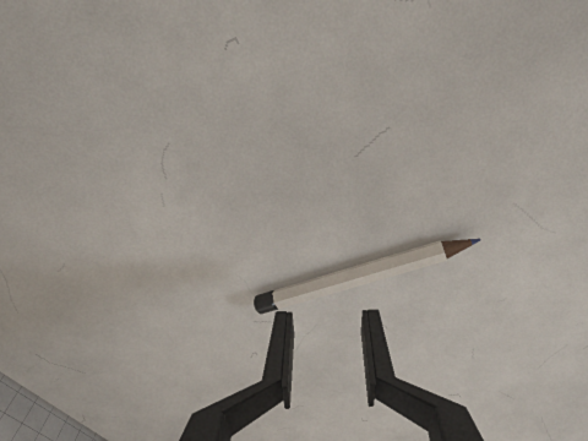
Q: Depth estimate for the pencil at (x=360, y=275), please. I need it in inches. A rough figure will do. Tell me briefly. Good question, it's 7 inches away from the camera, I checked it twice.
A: 7 inches, as you mentioned.
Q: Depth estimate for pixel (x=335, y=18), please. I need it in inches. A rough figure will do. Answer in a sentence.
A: That's 5 inches.
